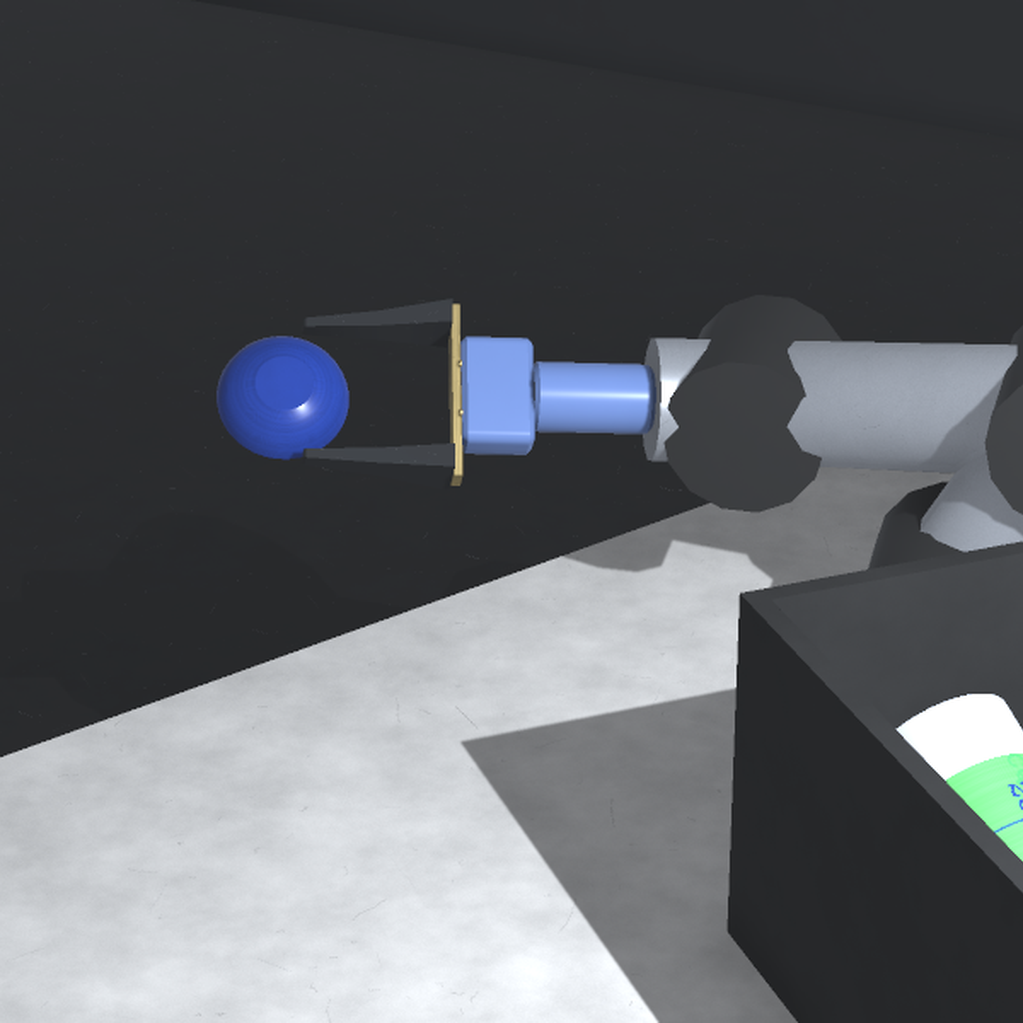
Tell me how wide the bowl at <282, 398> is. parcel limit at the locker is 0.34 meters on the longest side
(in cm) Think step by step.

Depth ~ 194.6 cm
Endpoints: (238, 352), (327, 442)
Apparent size = sqrt((327 - 238)**2 + (442 - 352)**2) = 127 px
Focal length ~ 3060 px
Real size = depth * apparent size / focal length = 194.6 * 127 / 3060 = 8.1 cm
